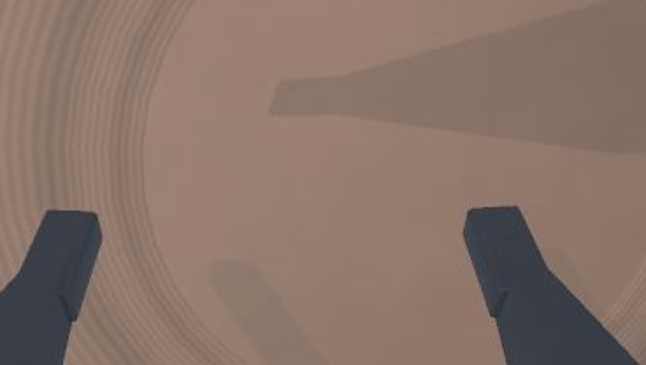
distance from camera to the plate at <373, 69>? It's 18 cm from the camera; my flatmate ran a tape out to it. 18 cm.
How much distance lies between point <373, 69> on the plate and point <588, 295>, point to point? 11.8 cm.
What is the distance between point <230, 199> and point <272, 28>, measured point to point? 5.5 cm.
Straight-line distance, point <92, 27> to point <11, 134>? 4.2 cm.
